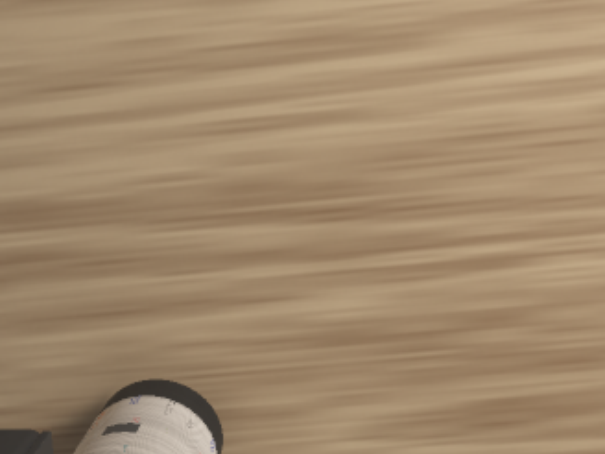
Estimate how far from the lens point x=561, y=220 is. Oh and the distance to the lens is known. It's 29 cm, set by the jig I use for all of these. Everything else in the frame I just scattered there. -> That's given as 29 cm.
